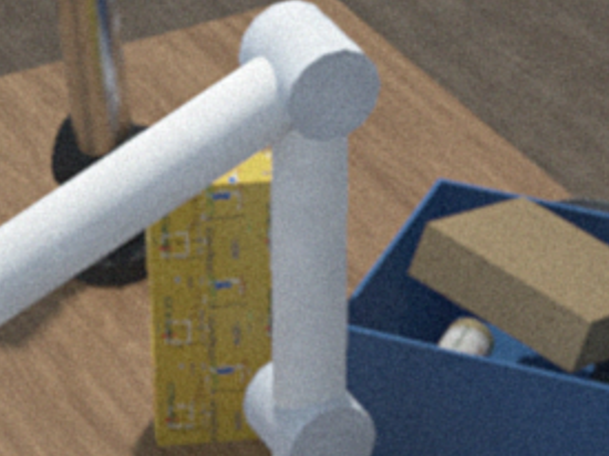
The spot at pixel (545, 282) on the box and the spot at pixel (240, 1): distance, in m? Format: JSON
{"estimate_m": 2.74}

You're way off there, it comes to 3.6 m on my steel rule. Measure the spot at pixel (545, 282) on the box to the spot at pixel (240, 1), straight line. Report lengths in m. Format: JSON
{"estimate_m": 3.6}

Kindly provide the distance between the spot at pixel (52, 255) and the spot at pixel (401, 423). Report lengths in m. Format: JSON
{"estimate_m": 0.72}

